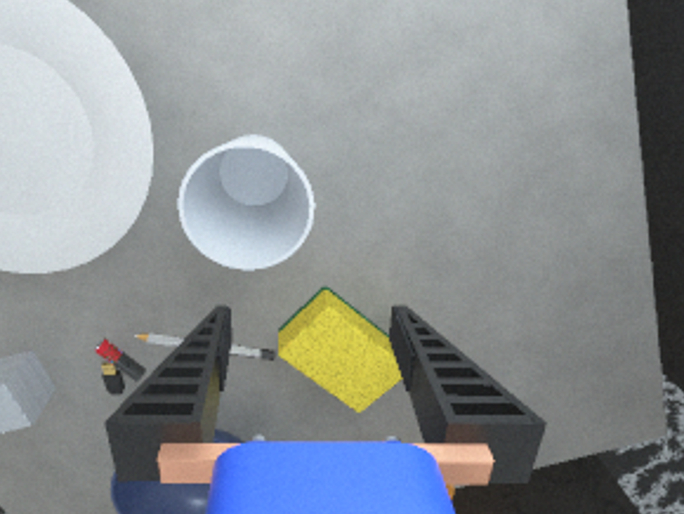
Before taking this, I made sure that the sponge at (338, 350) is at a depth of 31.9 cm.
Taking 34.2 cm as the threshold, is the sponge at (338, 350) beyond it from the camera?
No.
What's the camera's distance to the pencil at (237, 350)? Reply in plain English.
The camera sees the pencil at (237, 350) at a depth of 33.9 cm.
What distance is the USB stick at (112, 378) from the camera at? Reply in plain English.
In camera coordinates, the USB stick at (112, 378) has a depth of 33.7 cm.
